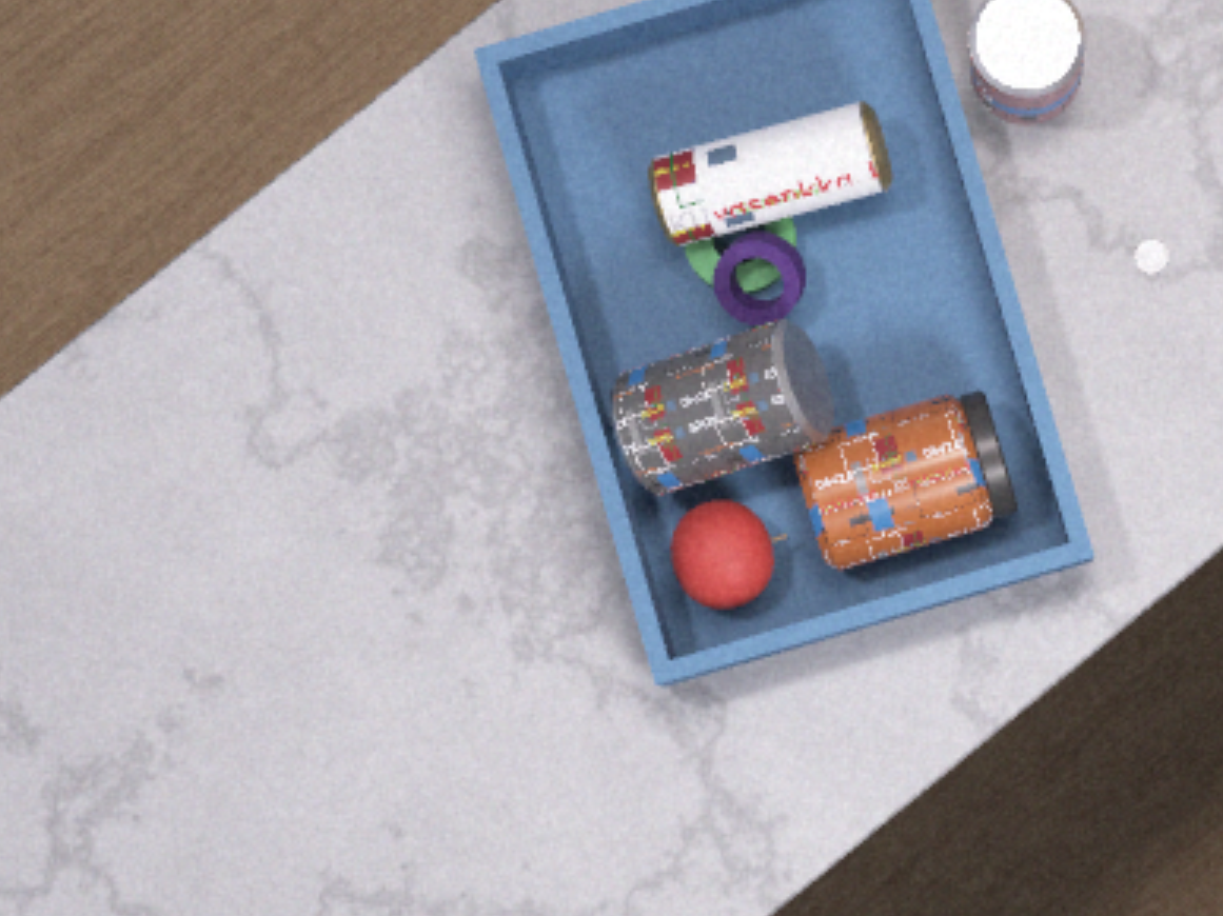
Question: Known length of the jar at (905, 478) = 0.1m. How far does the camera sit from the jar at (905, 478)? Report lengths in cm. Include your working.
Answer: Real span = 10.0 cm (given)
Opposite edges: (810, 506), (998, 451)
Span in pixels = sqrt((998 - 810)^2 + (506 - 451)^2) = 196 px
Focal length ≈ 4480 px
Depth = focal length * real span / span in pixels = 4480 * 10.0 / 196 = 228.6 cm
